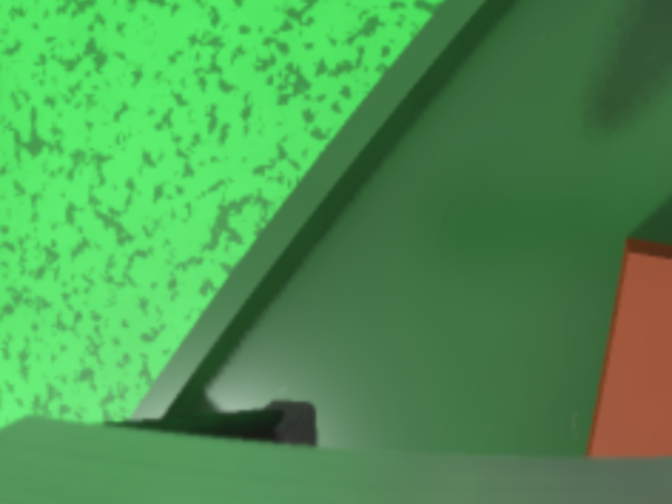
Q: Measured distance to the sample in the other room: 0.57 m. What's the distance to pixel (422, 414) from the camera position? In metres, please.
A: 0.234
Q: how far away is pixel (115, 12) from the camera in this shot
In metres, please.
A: 0.247
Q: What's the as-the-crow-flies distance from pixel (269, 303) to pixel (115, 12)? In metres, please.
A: 0.101
